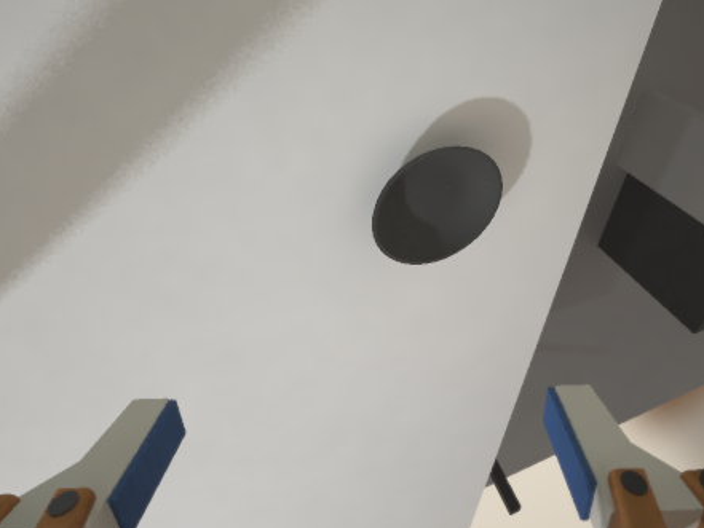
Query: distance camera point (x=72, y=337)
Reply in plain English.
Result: Around 321mm.
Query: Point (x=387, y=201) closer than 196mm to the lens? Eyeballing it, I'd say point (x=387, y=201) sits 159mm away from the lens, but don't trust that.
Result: no
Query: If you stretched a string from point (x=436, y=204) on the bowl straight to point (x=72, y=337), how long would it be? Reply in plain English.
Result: About 269mm.
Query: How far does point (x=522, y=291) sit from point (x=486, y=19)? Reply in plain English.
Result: roughly 302mm
